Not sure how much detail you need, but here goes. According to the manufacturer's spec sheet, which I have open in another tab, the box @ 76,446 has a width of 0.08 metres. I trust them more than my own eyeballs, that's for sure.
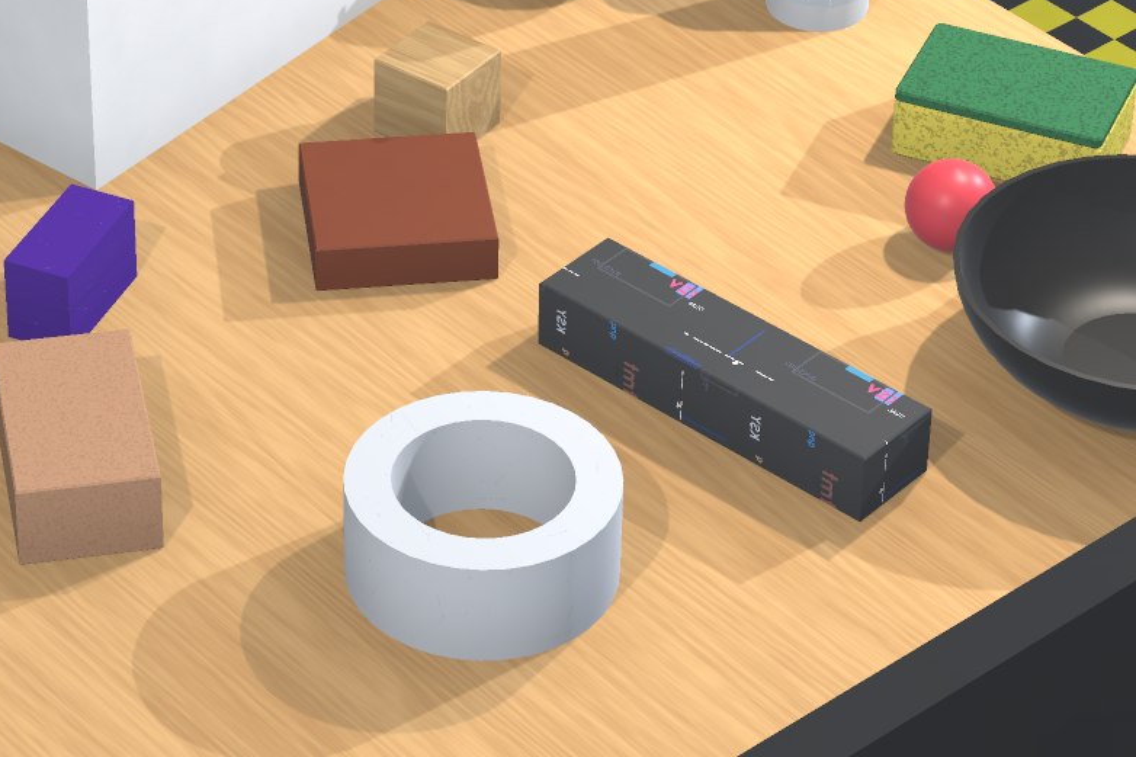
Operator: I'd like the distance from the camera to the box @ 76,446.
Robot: It's 2.29 metres away.
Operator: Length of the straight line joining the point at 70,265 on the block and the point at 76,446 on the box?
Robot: I get 0.16 metres.
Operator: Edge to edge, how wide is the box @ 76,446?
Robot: 0.08 metres wide.
